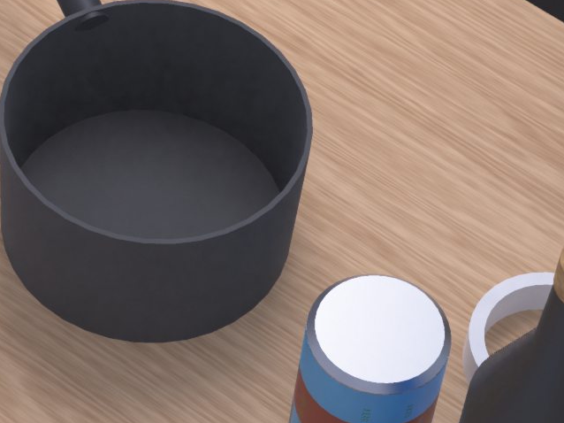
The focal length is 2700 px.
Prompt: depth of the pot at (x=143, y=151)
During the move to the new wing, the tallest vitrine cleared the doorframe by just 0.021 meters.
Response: 1.56 meters.

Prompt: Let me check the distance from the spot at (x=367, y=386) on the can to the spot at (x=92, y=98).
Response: 0.3 meters.

